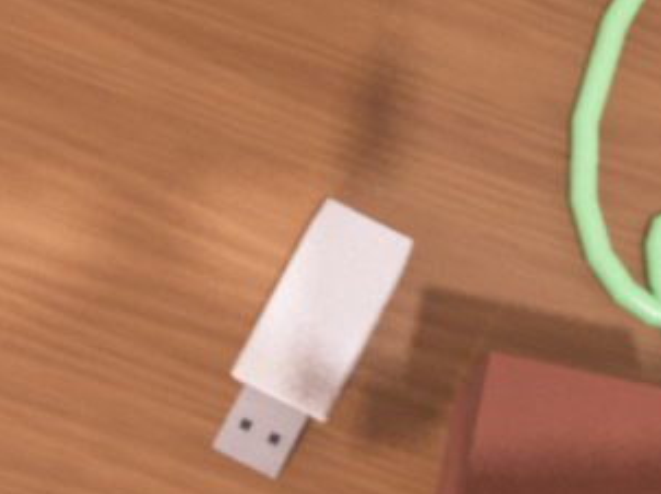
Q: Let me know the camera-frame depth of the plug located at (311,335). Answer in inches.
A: 7 inches
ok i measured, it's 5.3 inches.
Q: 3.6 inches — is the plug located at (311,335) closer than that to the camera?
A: No
